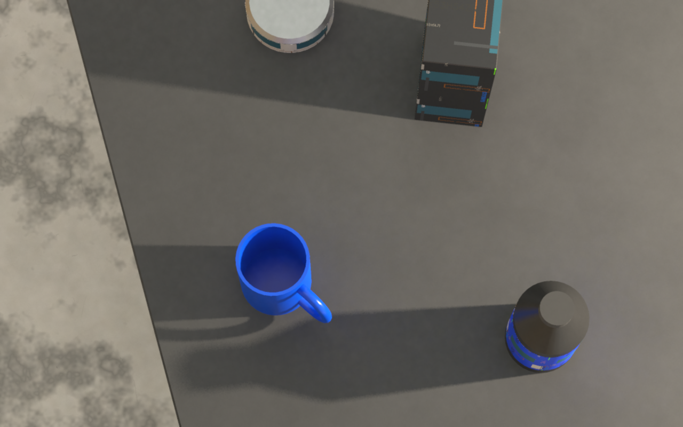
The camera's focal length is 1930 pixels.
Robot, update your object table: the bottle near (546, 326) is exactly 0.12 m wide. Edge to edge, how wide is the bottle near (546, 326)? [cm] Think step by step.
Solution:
Real size ≈ 12.0 cm (your figure)
So the width is 12.0 cm.
